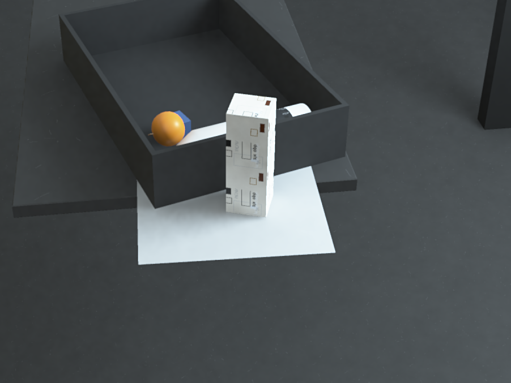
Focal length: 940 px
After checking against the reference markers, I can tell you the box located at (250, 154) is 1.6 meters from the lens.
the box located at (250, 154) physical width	0.08 meters.
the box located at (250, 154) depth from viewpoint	1.6 meters.
